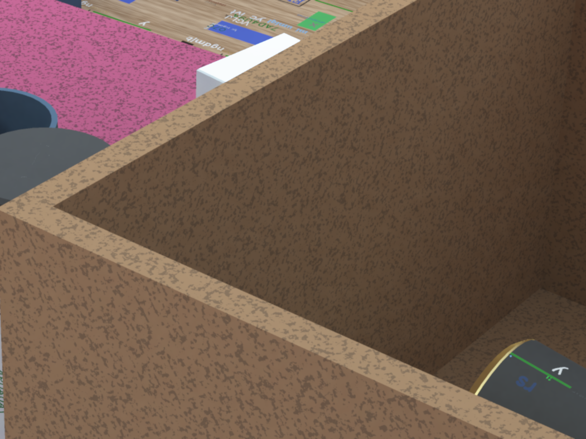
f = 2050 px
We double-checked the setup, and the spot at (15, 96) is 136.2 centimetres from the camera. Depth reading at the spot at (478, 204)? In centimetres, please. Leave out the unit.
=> 129.5
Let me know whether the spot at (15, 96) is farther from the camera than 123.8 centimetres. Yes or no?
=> yes
